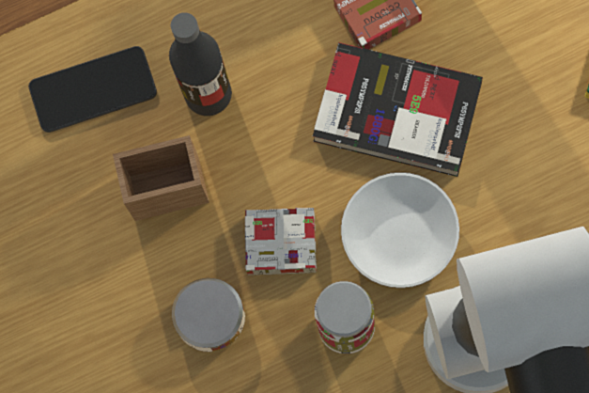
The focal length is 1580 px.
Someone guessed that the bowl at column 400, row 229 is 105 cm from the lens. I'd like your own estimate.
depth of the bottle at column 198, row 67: 184 cm.
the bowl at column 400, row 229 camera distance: 193 cm.
